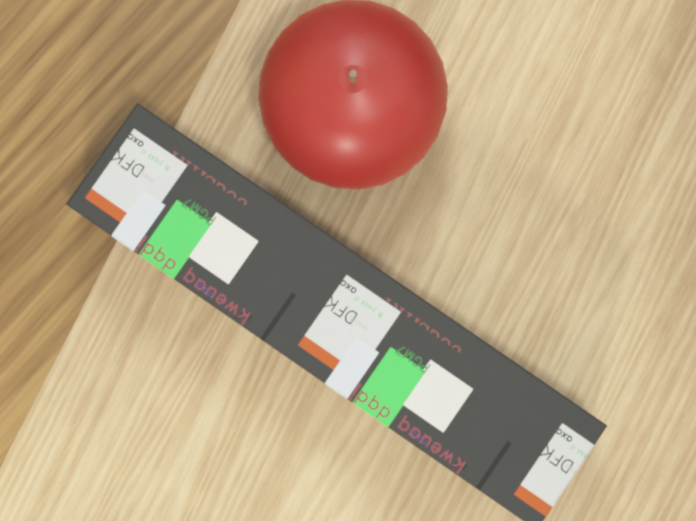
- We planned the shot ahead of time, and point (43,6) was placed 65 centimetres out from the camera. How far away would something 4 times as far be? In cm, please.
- That would be 260 centimetres.
